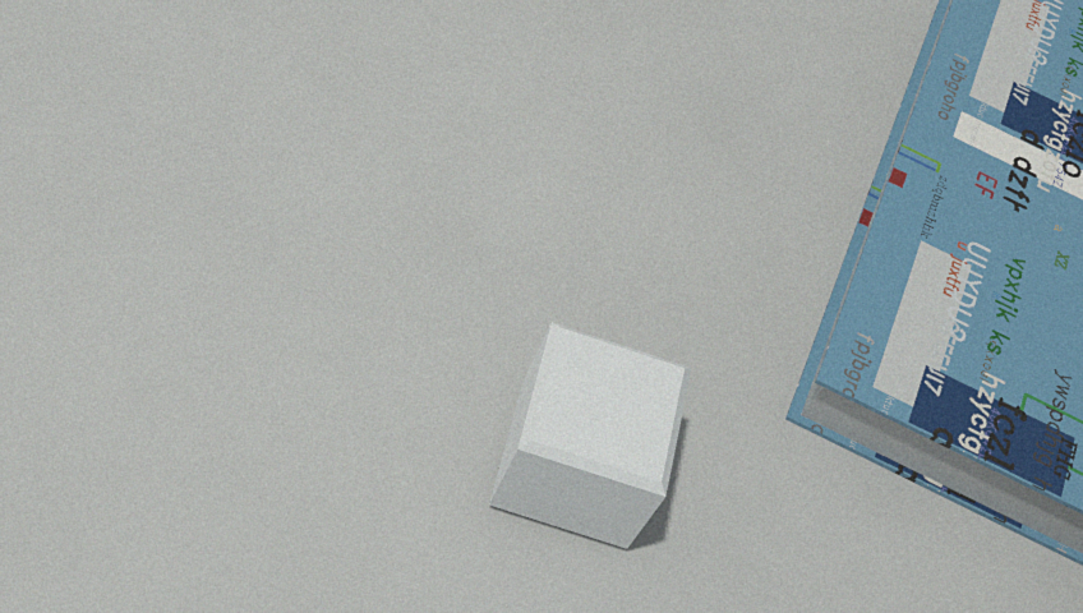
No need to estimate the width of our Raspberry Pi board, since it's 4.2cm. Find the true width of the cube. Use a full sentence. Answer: Measured across, the cube comes to 2.5cm.
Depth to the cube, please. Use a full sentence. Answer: The distance between the lens and the cube is 22cm.
